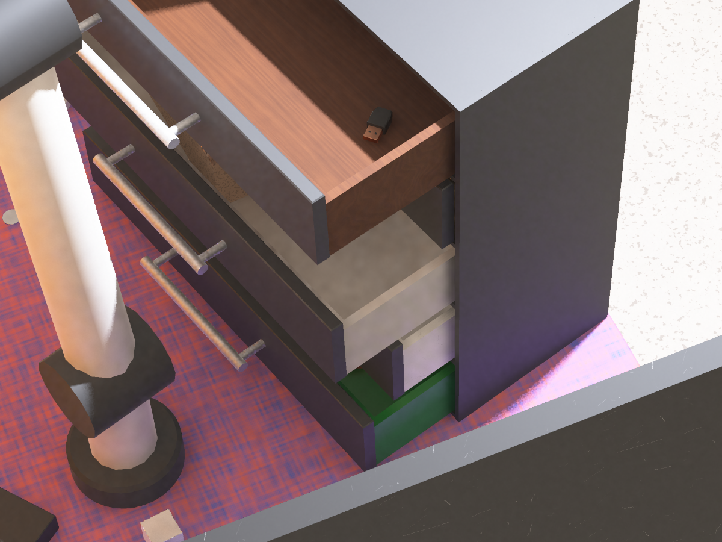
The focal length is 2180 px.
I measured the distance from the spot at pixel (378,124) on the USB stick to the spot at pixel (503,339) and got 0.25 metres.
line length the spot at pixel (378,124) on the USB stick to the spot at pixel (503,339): 0.25 metres
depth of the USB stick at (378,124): 1.44 metres
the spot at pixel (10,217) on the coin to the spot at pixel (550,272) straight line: 0.47 metres
